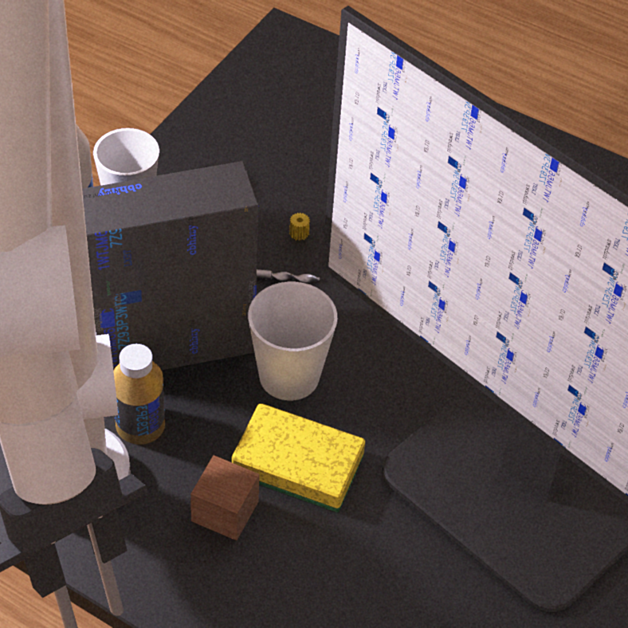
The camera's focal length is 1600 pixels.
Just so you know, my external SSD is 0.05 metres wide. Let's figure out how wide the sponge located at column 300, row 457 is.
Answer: Something like 0.08 metres.
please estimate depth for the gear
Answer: I'd say 1.7 metres.
